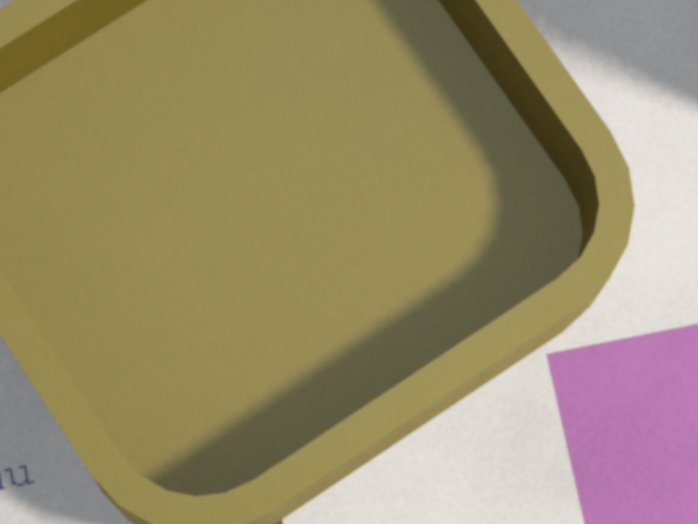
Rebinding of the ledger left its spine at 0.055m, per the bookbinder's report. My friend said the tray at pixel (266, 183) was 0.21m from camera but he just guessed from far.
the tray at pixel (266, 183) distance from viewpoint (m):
0.416
